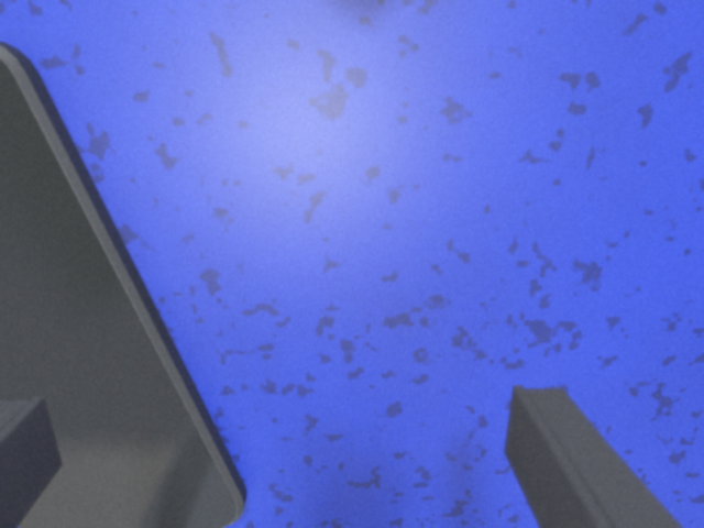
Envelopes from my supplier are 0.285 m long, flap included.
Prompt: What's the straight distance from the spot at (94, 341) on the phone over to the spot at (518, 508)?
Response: around 0.145 m

